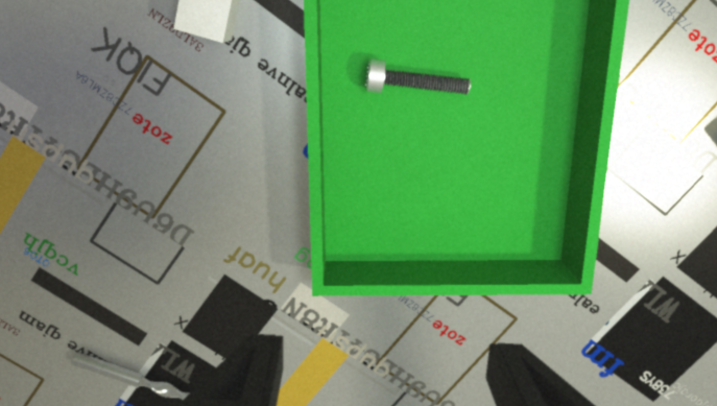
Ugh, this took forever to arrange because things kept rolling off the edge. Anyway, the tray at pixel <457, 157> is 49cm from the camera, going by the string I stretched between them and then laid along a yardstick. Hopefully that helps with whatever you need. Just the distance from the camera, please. 49cm.
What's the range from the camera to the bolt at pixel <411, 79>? 45.5cm.
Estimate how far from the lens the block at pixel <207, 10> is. 42.5cm.
